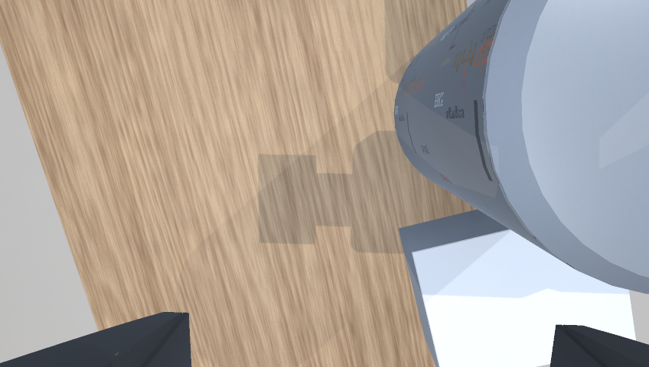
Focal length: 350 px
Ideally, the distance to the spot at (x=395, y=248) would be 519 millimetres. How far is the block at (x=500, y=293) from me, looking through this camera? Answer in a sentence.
Seen from the camera, the block at (x=500, y=293) lies at a depth of 142 millimetres.
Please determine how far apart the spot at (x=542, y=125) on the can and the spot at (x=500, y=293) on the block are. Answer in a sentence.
The Euclidean distance from the spot at (x=542, y=125) on the can to the spot at (x=500, y=293) on the block measures 107 millimetres.
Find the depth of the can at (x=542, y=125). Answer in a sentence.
Relative to the camera, the can at (x=542, y=125) sits at a depth of 57 millimetres.
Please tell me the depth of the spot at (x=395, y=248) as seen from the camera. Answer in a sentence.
The spot at (x=395, y=248) sits 176 millimetres from the camera.
